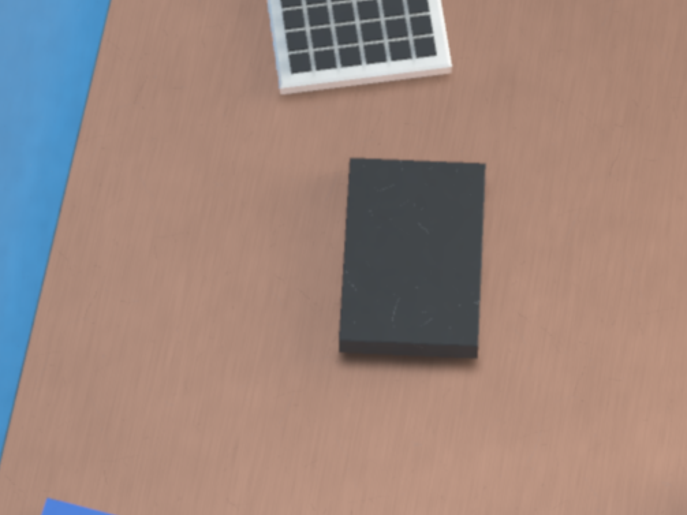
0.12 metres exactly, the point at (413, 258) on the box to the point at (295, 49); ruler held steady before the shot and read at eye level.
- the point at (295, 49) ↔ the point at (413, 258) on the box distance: 0.12 metres.
